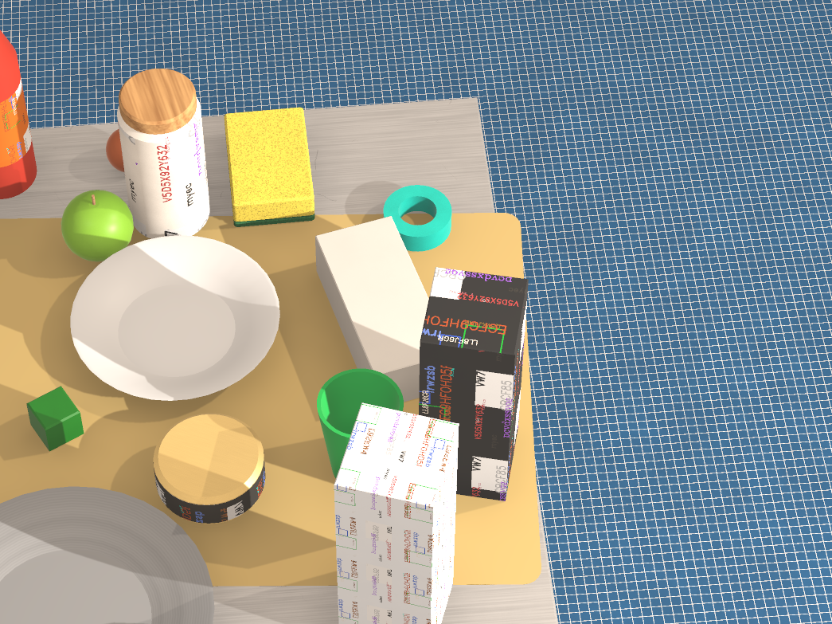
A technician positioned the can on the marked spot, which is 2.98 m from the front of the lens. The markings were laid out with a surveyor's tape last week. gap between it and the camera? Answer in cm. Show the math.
Distance ≈ 298.0 cm (from the question)
So the depth is 298.0 cm.
